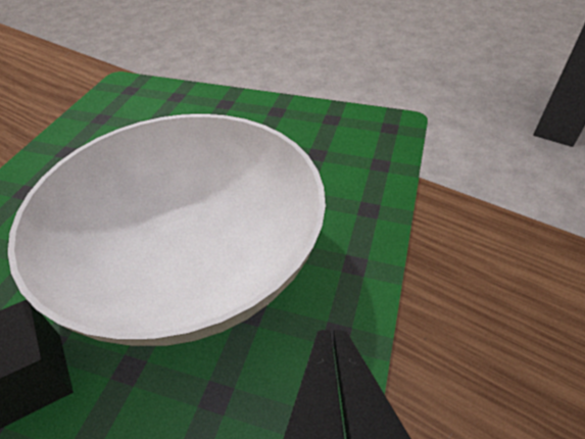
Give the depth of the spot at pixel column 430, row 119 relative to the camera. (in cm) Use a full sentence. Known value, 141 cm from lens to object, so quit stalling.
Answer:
The range from the camera to the spot at pixel column 430, row 119 is 141 cm.
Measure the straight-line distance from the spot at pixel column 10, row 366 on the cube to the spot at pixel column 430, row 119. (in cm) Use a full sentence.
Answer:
Taking depth into account, the spot at pixel column 10, row 366 on the cube and the spot at pixel column 430, row 119 are 141 cm apart.
